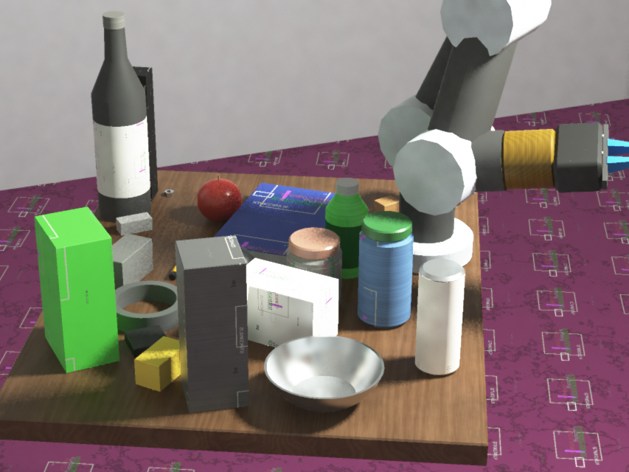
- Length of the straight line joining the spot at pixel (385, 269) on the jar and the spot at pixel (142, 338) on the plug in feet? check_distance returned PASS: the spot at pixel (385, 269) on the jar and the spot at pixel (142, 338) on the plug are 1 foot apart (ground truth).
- Straight line: 1 foot.
